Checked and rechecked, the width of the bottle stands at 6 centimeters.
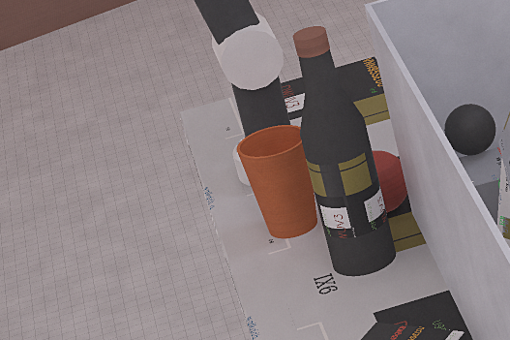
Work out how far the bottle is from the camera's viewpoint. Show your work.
True size: about 6.0 cm (as stated)
Edges: (305, 158), (368, 143)
Size in the image = sqrt((368 - 305)^2 + (158 - 143)^2) = 65 px
Focal length: about 1950 px
Depth = focal length * true size / size in the image = 1950 * 6.0 / 65 = 180.0 cm
